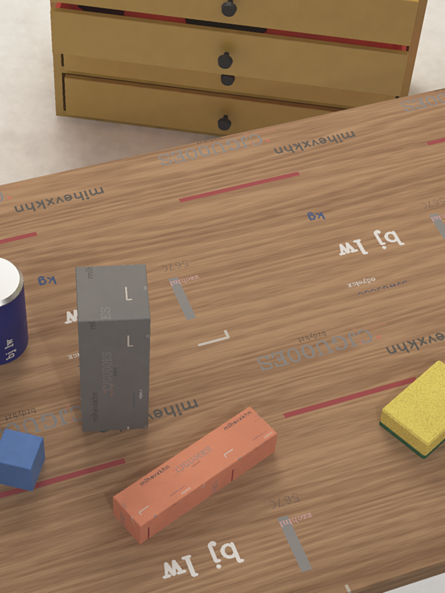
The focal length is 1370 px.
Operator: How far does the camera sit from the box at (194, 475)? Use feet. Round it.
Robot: ~5 feet
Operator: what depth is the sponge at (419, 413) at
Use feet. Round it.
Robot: ~5 feet
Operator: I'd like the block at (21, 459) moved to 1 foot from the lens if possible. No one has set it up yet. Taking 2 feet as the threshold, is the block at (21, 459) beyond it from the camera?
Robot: yes
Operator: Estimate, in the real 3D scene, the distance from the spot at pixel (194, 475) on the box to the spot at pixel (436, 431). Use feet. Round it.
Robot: ~1 foot
